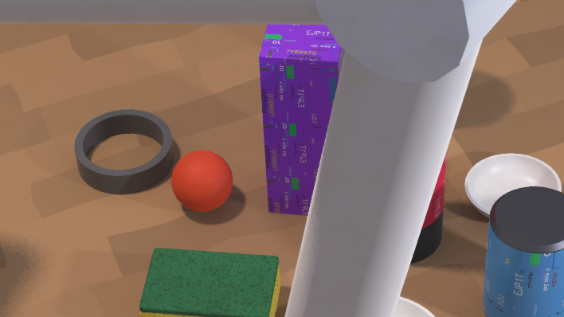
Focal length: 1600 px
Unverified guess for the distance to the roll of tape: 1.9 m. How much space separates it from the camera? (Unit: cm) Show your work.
Physical size: about 8.9 cm
Endpoints: (76, 158), (172, 145)
Size in pixels = sqrt((172 - 76)^2 + (158 - 145)^2) = 97 px
Depth = focal length * physical size / size in pixels = 1600 * 8.9 / 97 = 146.8 cm
